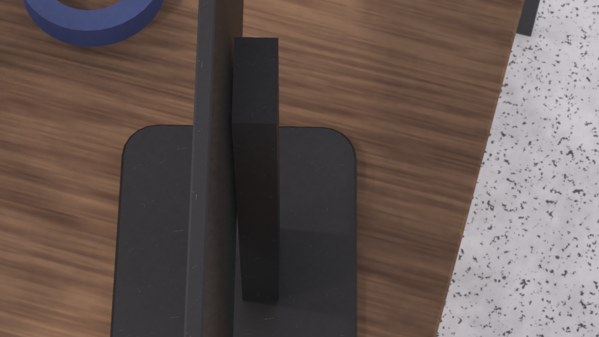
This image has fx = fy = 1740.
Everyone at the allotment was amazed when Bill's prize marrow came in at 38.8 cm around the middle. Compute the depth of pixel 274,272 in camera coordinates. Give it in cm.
116.3
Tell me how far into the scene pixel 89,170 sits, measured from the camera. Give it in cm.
126.3
